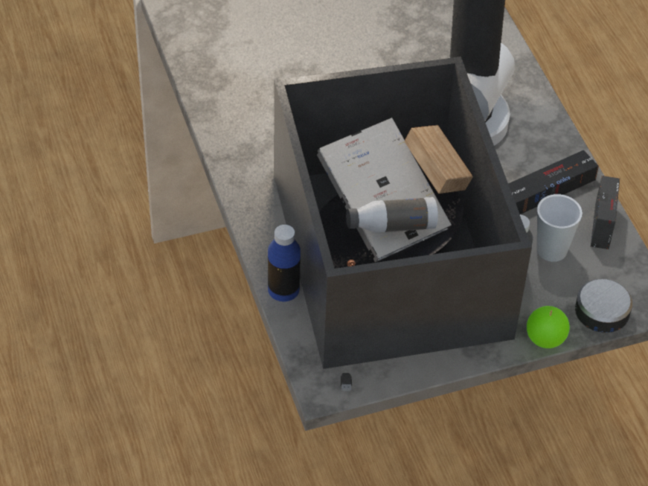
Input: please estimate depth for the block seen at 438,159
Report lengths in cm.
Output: 258
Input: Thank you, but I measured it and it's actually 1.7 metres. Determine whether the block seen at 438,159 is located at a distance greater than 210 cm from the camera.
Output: no
